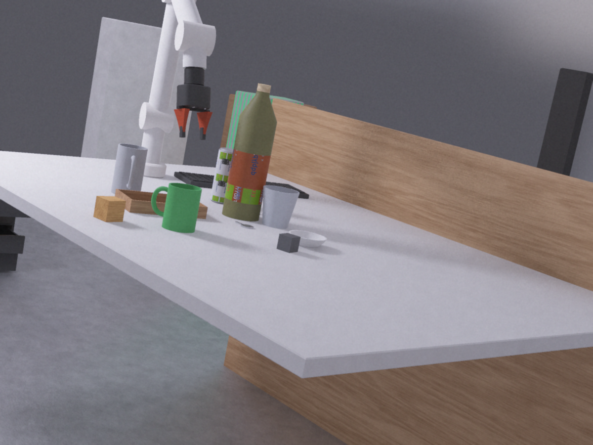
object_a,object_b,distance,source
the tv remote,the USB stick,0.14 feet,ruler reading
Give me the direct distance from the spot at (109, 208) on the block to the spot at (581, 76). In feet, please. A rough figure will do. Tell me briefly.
Roughly 6 feet in a straight line.
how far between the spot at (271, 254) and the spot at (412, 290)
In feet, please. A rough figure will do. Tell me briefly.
I get 1 foot.
